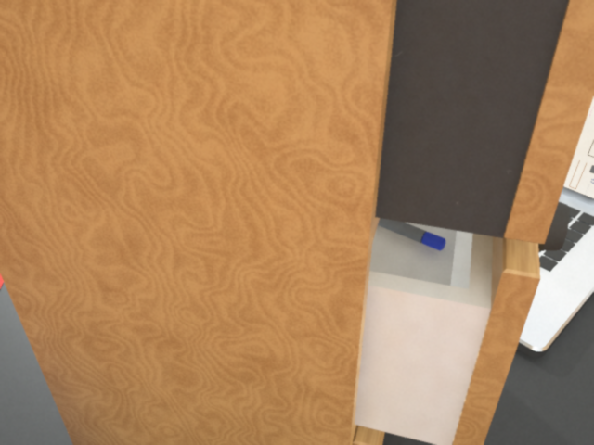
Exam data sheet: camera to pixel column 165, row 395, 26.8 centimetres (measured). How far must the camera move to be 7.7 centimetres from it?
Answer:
19.1 centimetres.
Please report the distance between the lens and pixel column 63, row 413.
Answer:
30.8 centimetres.
